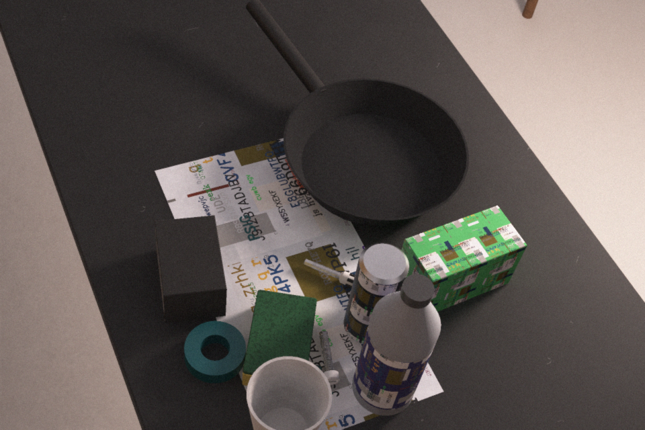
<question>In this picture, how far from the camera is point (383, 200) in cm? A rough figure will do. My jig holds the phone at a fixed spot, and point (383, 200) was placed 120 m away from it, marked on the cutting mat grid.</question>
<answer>I think there's been a mix-up: it looks like 116 cm, not 120 m.</answer>
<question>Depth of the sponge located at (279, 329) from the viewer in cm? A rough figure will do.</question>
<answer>100 cm.</answer>
